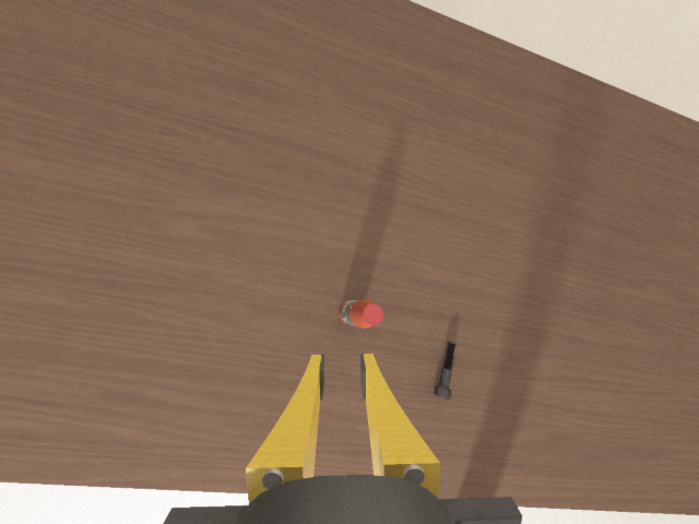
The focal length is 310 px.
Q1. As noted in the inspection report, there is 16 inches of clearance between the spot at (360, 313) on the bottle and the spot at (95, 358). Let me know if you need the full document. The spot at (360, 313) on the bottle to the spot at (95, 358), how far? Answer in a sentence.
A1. I'll go with the given 16 inches.

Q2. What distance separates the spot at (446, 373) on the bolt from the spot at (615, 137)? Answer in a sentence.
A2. I get 30.1 inches.

